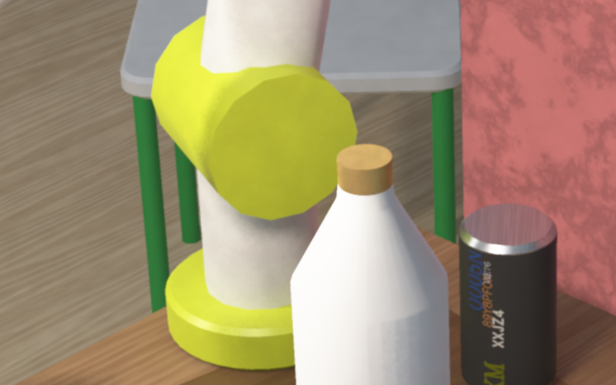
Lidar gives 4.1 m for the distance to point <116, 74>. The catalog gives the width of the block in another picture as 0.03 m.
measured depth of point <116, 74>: 4.1 m
